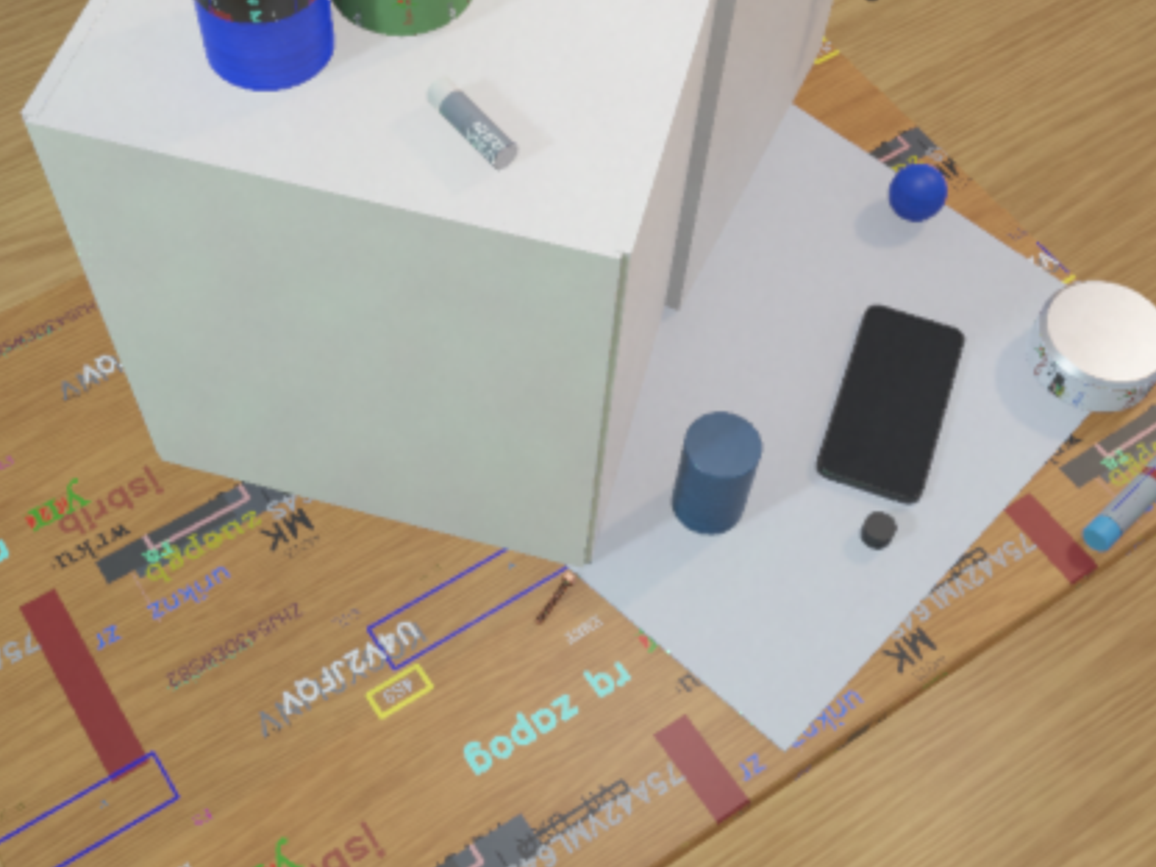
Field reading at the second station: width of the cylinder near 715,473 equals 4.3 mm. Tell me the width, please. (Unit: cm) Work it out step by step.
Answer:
4.3 mm can't be right, so I'll go by the picture.
Depth ≈ 82.3 cm
Edges: (680, 462), (751, 484)
Span in pixels = √((751 - 680)² + (484 - 462)²) = 74 px
Focal length ≈ 1430 px
Physical span = depth · span in pixels / focal length = 82.3 · 74 / 1430 = 4.3 cm
